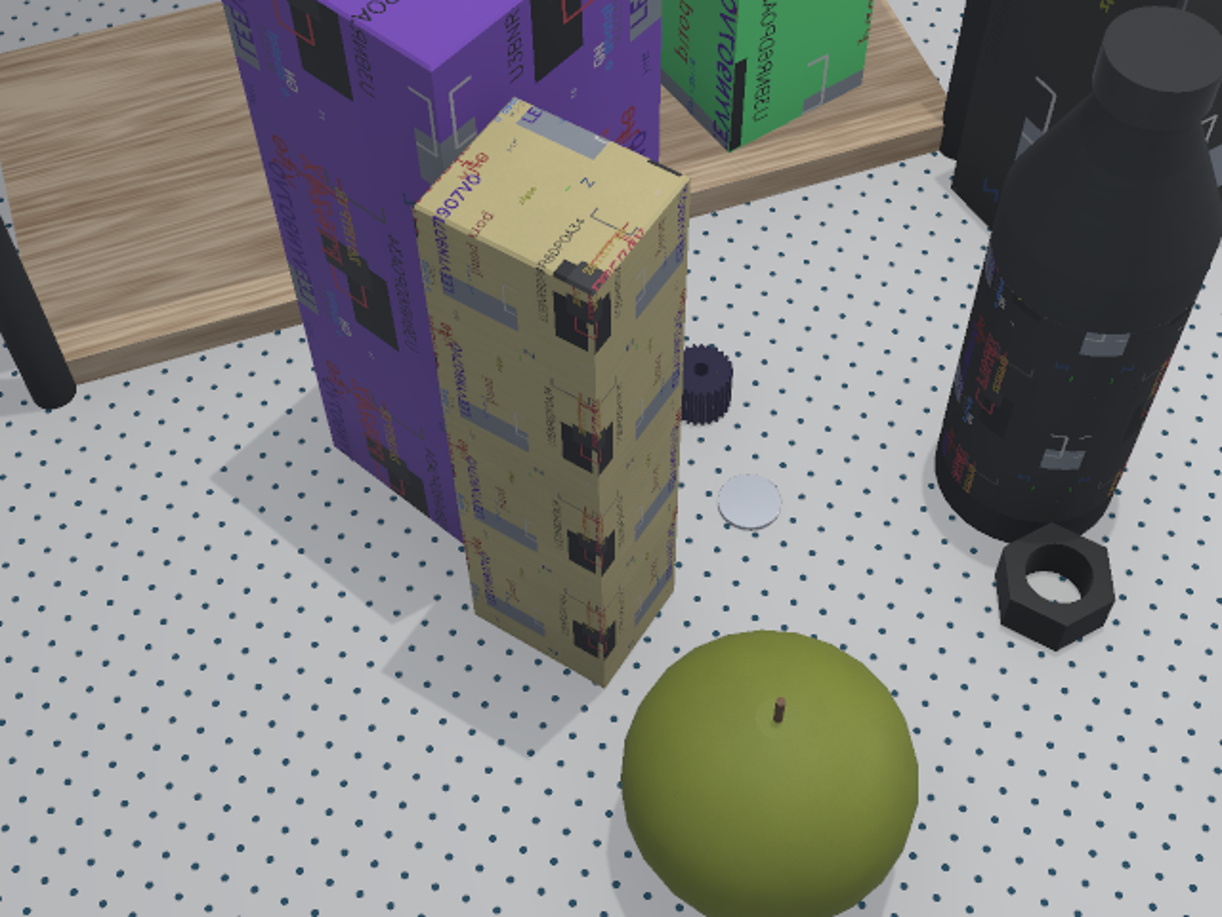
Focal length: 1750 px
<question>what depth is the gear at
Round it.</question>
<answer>That's 58 centimeters.</answer>
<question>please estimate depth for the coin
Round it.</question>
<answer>Depth: 57 centimeters.</answer>
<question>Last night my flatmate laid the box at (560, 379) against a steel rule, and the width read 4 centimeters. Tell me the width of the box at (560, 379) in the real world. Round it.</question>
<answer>4 centimeters wide.</answer>
